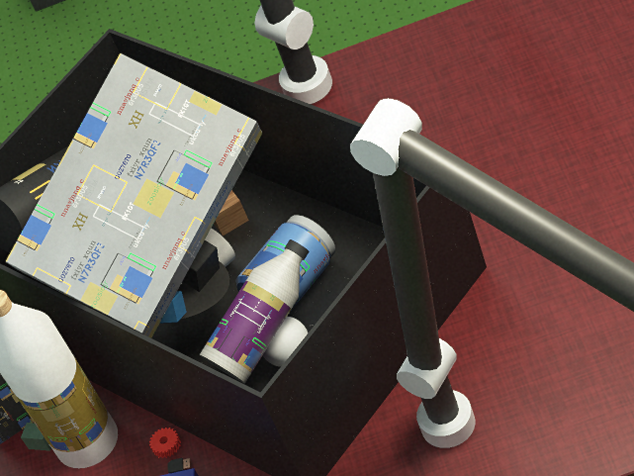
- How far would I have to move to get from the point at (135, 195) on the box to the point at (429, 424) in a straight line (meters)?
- 0.47 metres
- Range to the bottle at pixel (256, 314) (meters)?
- 2.33 metres
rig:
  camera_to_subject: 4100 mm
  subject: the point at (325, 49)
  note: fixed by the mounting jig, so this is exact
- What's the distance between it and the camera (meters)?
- 4.1 metres
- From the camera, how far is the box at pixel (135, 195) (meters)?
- 2.3 metres
